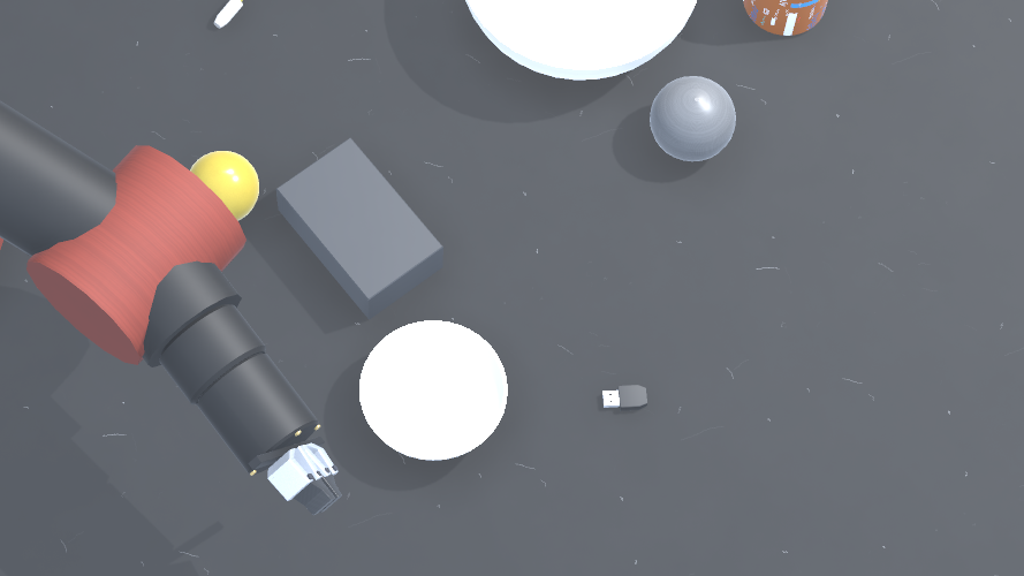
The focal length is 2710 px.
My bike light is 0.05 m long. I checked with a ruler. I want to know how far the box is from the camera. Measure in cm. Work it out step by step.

Physical size ≈ 12.3 cm
Edges: (309, 166), (410, 288)
Size in pixels = √((410 − 309)² + (288 − 166)²) = 158 px
Distance from the camera = focal length × physical size ÷ size in pixels = 2710 × 12.3 ÷ 158 = 211.0 cm
